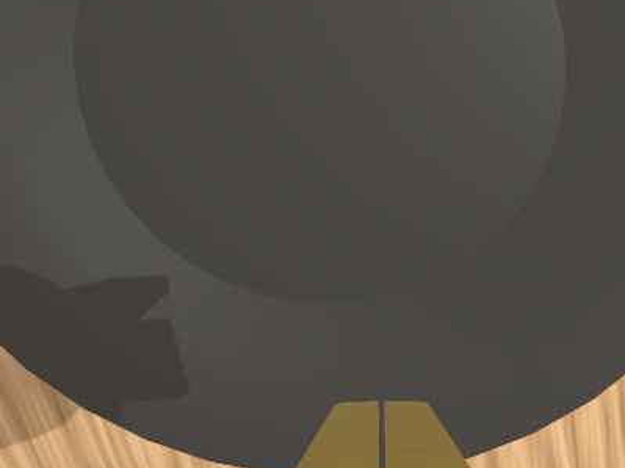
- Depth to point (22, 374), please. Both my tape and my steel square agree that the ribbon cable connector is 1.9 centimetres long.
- 24.5 centimetres
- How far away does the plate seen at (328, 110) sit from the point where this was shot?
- 19.4 centimetres
